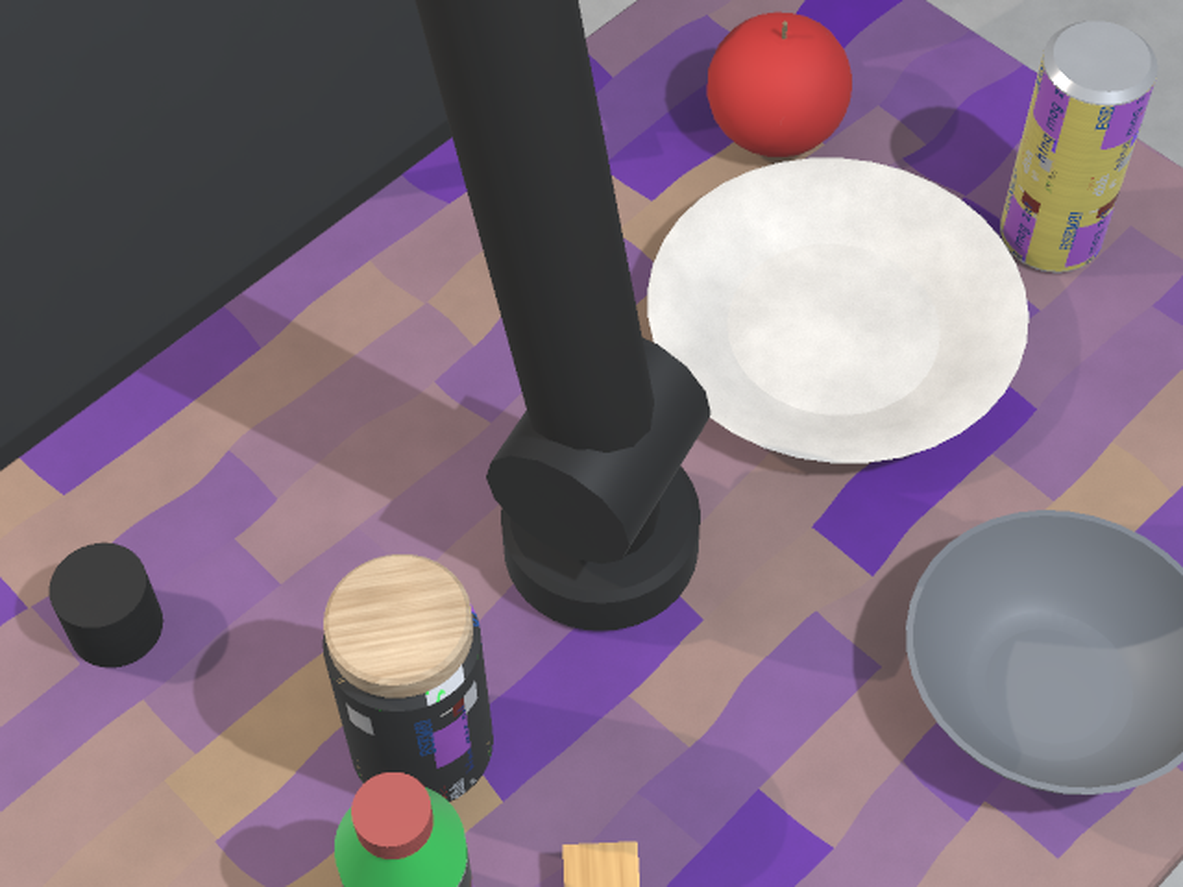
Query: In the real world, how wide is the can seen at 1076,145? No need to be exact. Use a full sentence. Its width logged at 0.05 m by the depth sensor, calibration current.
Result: The can seen at 1076,145 has a width of 0.05 m.
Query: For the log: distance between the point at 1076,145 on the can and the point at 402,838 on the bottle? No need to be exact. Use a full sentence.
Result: The straight-line distance between the point at 1076,145 on the can and the point at 402,838 on the bottle is 0.45 m.
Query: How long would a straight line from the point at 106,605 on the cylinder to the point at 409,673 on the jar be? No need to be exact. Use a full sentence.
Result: The vector from the point at 106,605 on the cylinder to the point at 409,673 on the jar has a length of 0.18 m.
